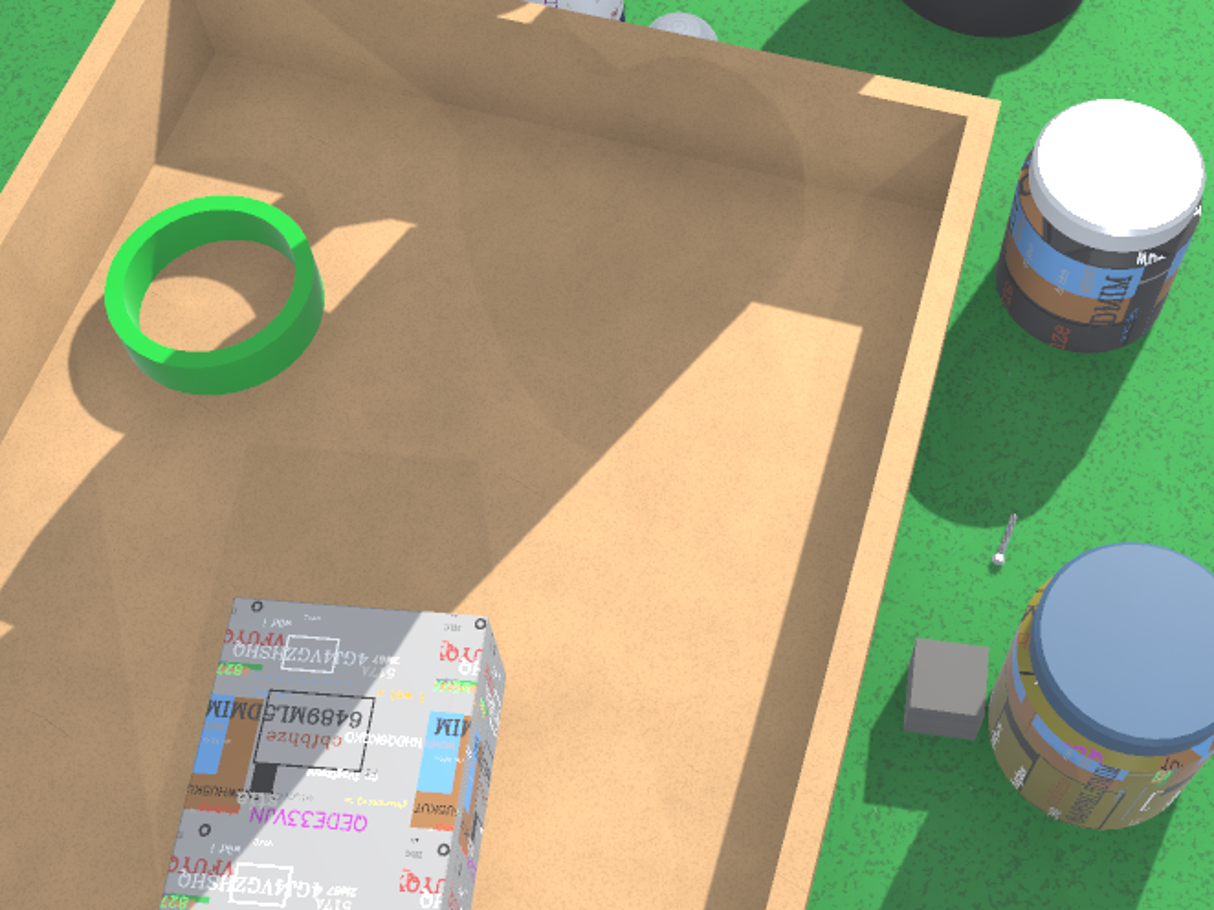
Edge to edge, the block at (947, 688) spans 0.03 m.
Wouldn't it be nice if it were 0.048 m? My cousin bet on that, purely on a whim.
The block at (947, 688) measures 0.03 m across.
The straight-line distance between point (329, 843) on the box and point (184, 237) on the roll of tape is 0.32 m.
